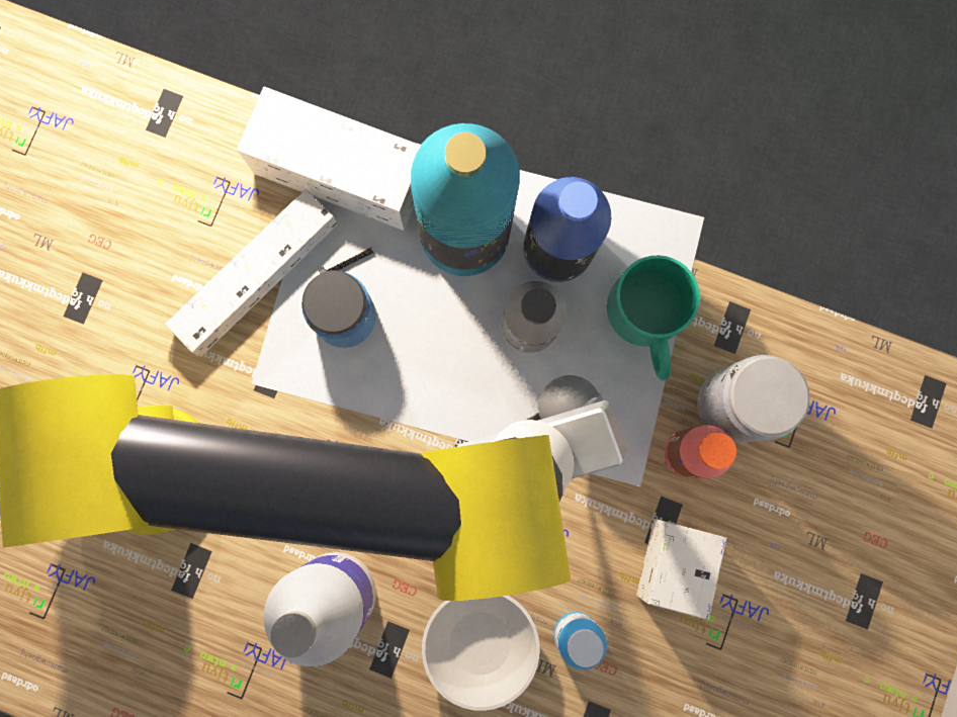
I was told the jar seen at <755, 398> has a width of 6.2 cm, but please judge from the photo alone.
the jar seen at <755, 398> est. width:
6.9 cm
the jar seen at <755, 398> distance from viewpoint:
106 cm
